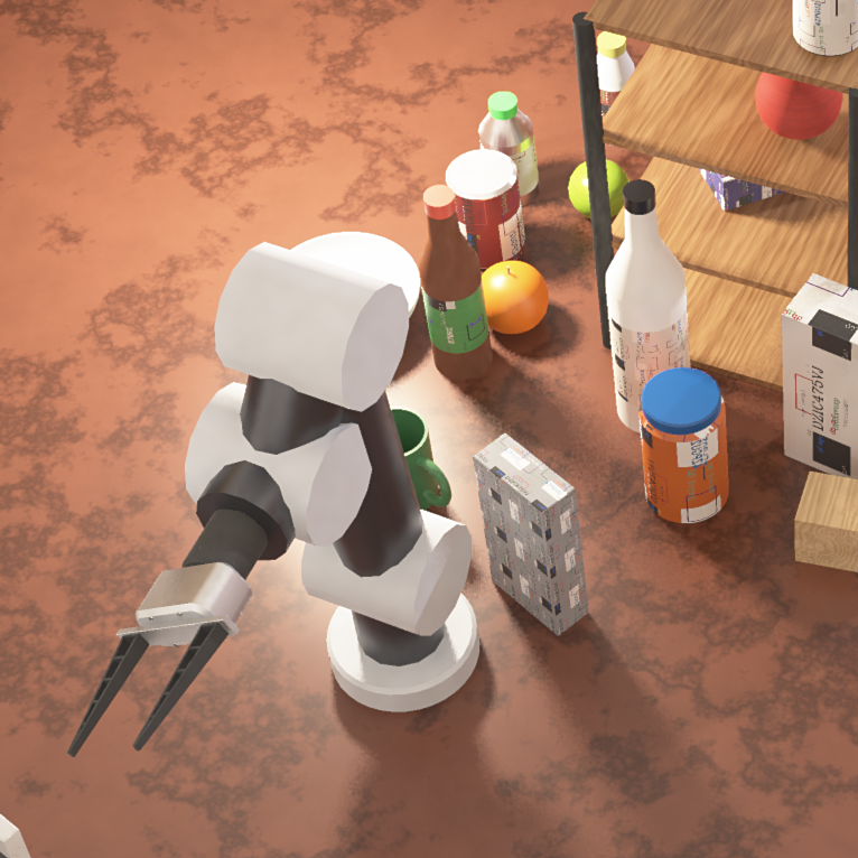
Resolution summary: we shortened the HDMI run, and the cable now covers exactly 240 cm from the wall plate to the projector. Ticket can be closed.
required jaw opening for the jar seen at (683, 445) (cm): 8
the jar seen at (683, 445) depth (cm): 255
